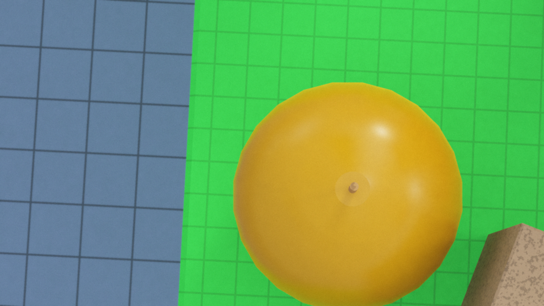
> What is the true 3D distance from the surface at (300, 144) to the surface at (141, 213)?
78.7 centimeters.
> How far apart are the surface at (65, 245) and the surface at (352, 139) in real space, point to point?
80.3 centimeters.
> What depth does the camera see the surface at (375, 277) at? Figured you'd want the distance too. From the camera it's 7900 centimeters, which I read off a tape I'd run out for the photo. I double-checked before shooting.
About 48.7 centimeters, going by the photo. Is 7900 centimeters a typo?
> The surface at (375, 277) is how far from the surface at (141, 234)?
78.6 centimeters.
